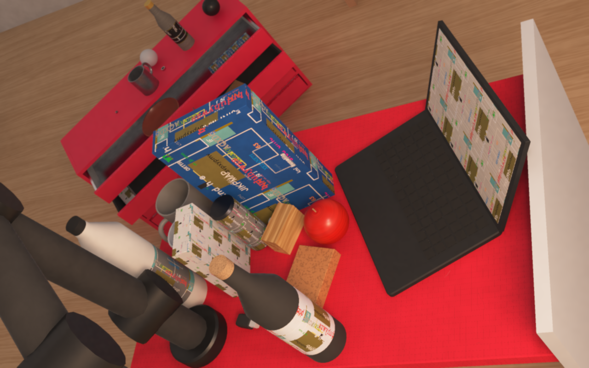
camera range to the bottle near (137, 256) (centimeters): 124
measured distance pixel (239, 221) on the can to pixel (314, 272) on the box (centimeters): 17
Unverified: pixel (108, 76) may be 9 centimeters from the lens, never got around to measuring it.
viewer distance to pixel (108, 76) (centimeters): 384
